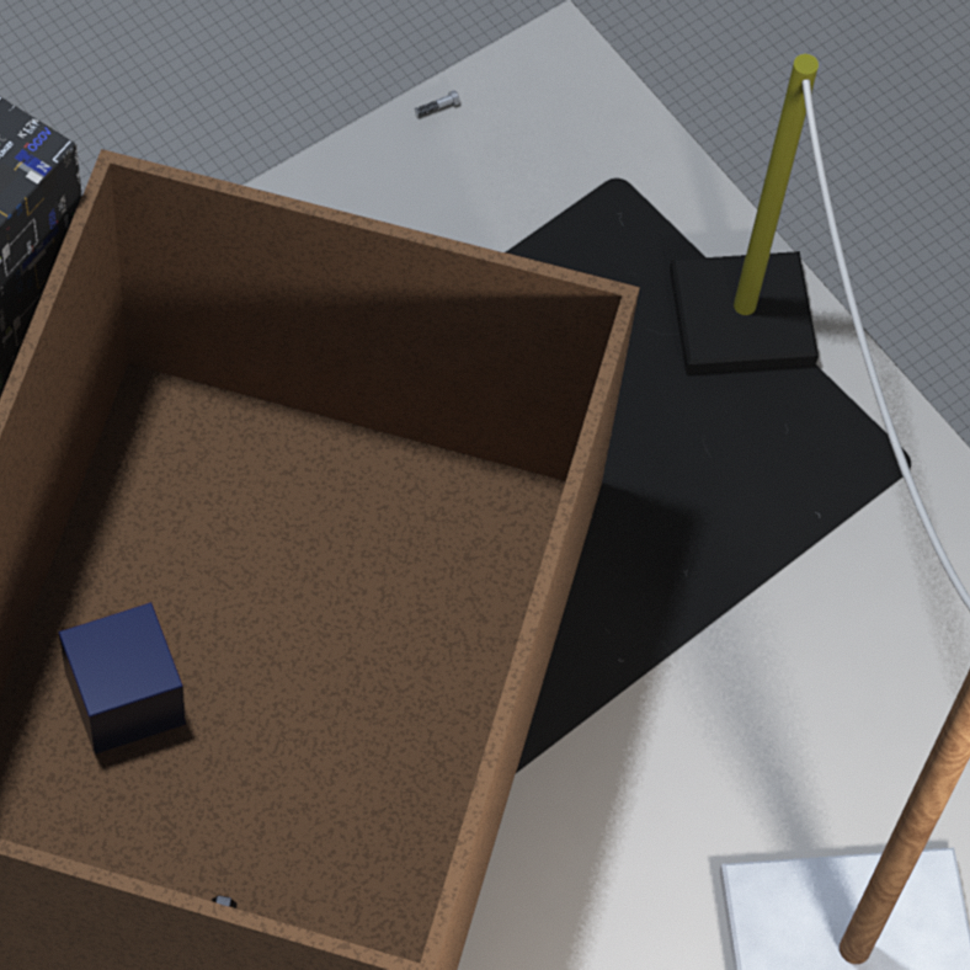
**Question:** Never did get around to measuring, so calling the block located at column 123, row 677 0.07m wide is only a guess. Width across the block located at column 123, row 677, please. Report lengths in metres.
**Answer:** 0.06m

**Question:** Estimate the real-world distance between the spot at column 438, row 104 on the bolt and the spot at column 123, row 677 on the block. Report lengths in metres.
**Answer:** 0.46m

